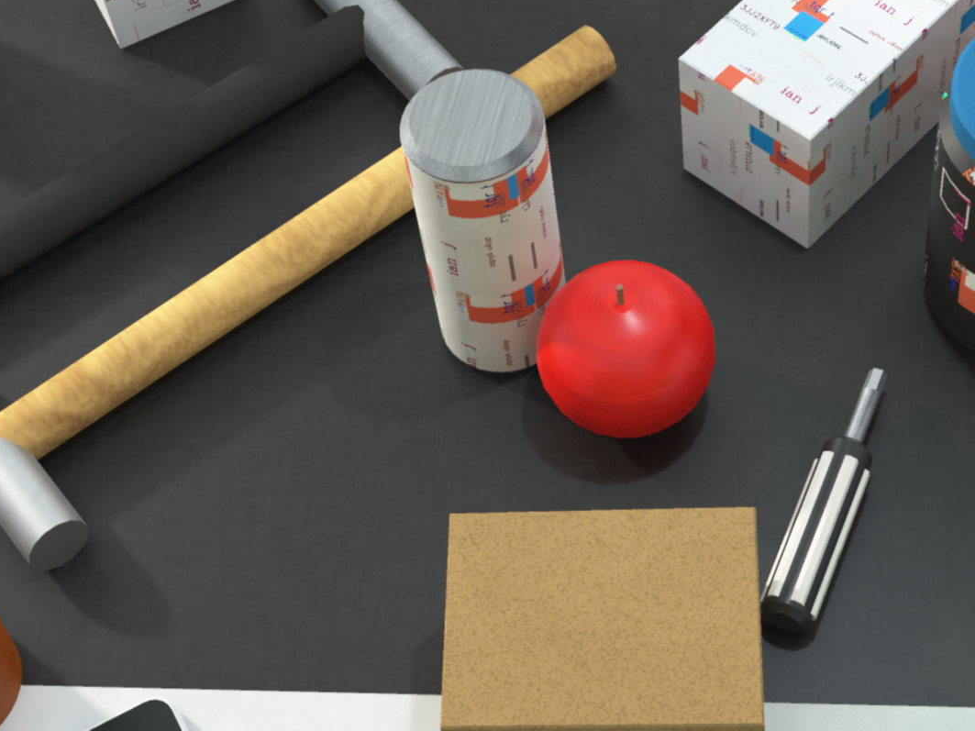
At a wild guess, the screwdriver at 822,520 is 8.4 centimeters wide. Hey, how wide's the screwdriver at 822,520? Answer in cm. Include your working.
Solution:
Depth ≈ 84.1 cm
Edges: (803, 489), (856, 508)
Apparent span = sqrt((856 - 803)^2 + (508 - 489)^2) = 56 px
Focal length ≈ 2240 px
Physical span = depth * apparent span / focal length = 84.1 * 56 / 2240 = 2.1 cm
